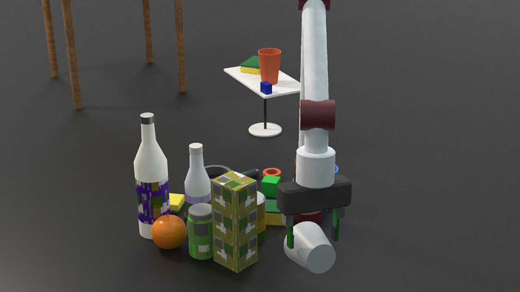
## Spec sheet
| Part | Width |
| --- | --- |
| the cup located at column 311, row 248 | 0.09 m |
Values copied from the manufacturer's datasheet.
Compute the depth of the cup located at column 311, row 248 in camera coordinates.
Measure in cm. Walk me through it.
Physical size ≈ 9.0 cm (your figure)
Opposite edges: (293, 234), (334, 261)
Apparent size = sqrt((334 - 293)^2 + (261 - 234)^2) = 49 px
Focal length ≈ 730 px
Depth = focal length * physical size / apparent size = 730 * 9.0 / 49 = 134.1 cm
